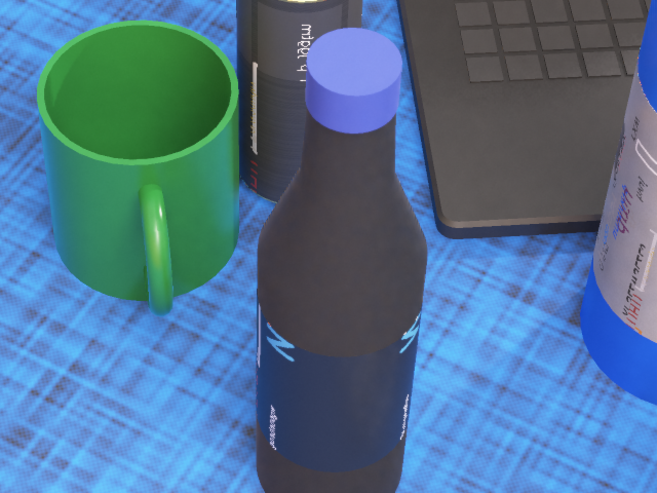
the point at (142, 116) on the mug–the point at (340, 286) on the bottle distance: 0.236 m
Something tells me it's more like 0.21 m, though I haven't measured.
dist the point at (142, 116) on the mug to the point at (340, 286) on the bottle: 0.236 m
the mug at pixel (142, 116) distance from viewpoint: 0.834 m
